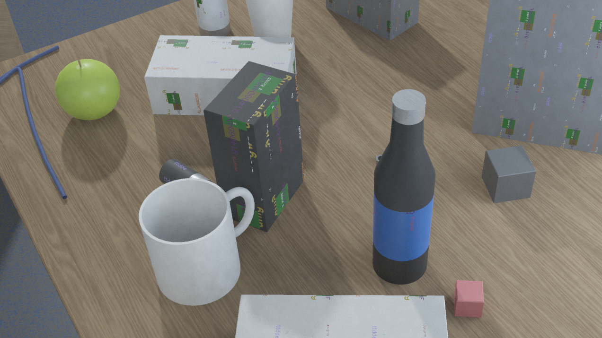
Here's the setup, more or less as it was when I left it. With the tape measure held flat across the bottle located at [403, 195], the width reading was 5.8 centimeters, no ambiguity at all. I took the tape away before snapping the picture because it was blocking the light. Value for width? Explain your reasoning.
Actual size ≈ 5.8 cm (your figure)
No estimate is needed, so the answer is 5.8 cm.
